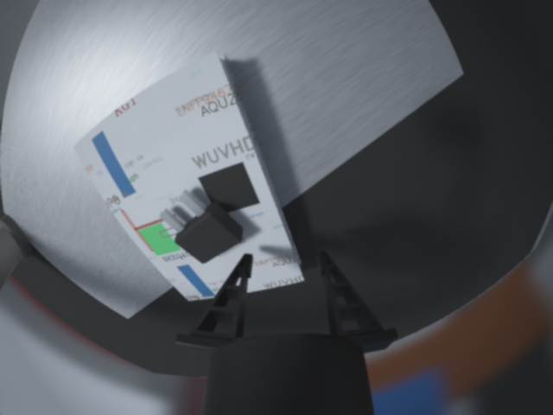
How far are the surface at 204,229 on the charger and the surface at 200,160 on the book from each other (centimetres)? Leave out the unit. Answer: 4.2
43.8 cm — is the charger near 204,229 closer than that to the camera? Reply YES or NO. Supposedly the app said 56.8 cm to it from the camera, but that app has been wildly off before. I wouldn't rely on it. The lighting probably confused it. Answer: YES
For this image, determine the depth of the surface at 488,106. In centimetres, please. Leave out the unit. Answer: 11
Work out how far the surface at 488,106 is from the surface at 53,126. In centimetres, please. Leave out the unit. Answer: 38.9
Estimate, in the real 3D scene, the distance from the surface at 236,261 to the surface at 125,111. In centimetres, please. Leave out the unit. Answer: 13.3
